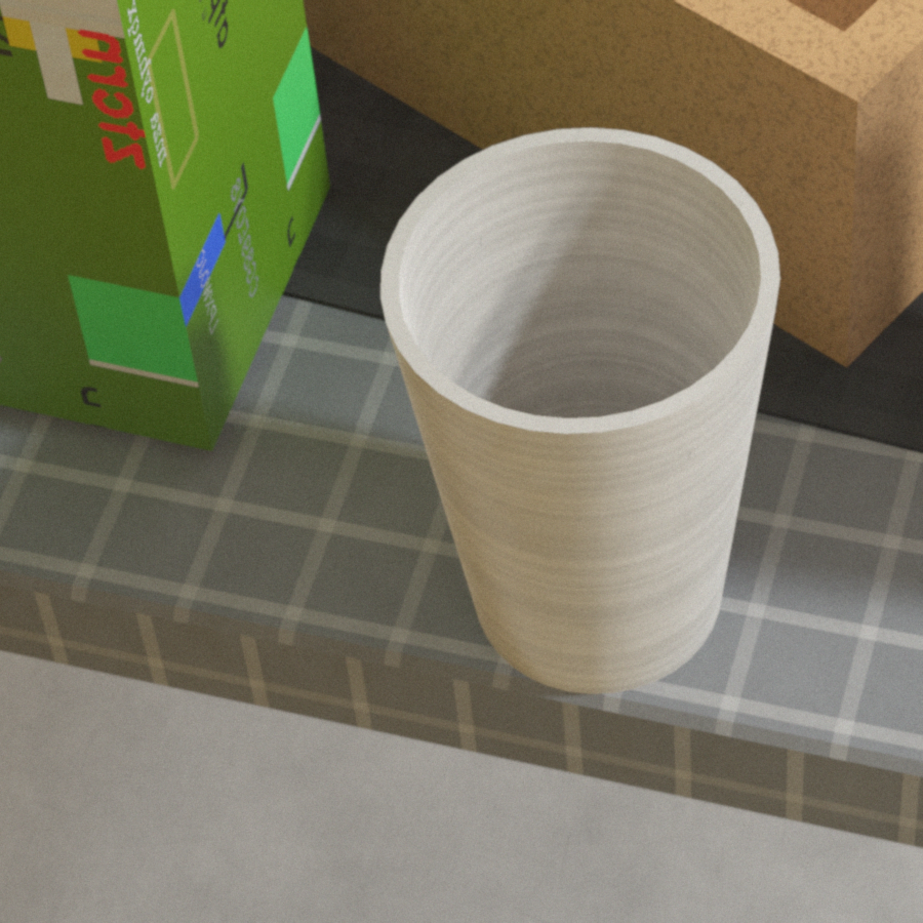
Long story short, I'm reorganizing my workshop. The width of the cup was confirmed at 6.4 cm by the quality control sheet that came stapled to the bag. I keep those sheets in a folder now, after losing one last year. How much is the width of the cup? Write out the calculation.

Actual size = 6.4 cm (your figure)
Answer: 6.4 cm
